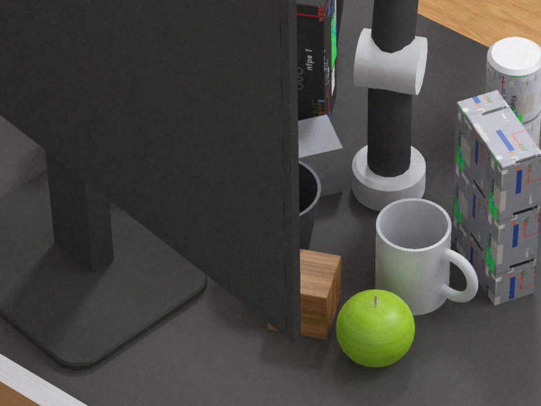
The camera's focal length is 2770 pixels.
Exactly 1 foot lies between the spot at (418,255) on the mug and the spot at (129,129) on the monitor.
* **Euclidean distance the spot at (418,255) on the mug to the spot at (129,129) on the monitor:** 1 foot
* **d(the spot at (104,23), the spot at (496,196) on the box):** 1.3 feet
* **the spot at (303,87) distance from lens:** 8.7 feet
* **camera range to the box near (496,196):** 8 feet
